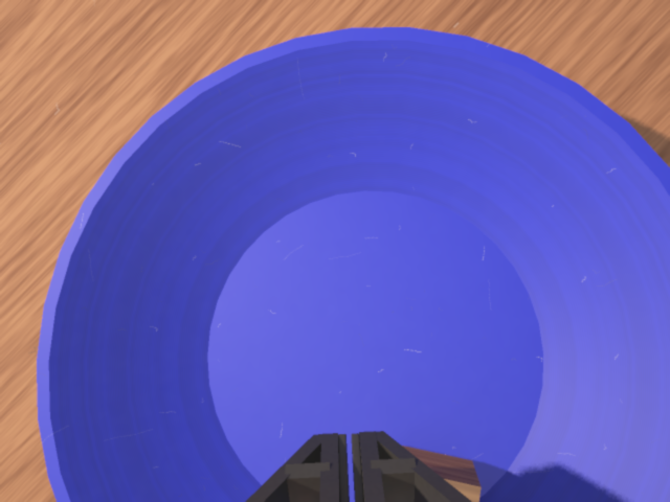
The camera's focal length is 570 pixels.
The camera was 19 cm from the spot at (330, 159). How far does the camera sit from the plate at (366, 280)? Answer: 18.9 cm
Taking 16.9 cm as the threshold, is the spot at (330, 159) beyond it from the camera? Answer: Yes
